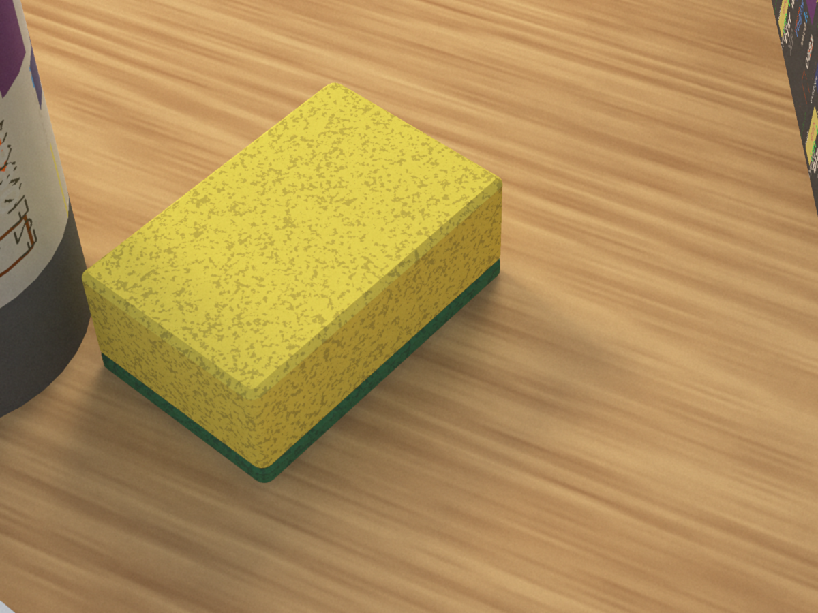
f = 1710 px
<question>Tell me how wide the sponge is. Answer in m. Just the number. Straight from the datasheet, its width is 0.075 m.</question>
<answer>0.075</answer>
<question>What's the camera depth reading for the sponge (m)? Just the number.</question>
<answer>0.453</answer>
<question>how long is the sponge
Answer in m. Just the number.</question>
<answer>0.109</answer>
